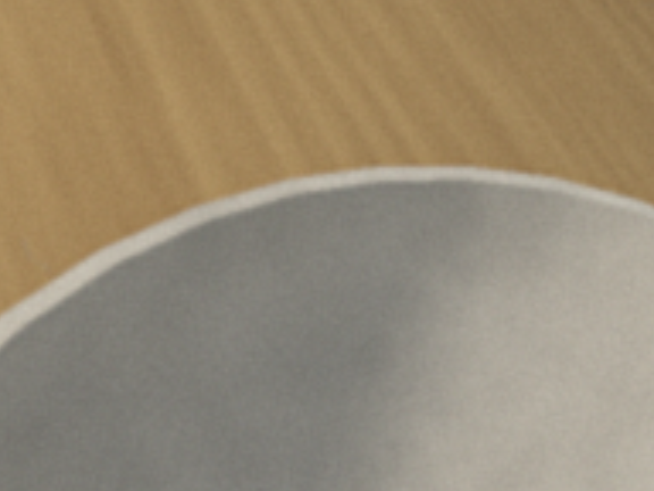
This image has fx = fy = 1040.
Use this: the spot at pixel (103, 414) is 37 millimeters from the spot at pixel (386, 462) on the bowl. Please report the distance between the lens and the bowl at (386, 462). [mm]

139 millimeters

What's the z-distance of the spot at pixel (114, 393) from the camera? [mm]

123 millimeters

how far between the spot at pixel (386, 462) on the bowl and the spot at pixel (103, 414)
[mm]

37 millimeters

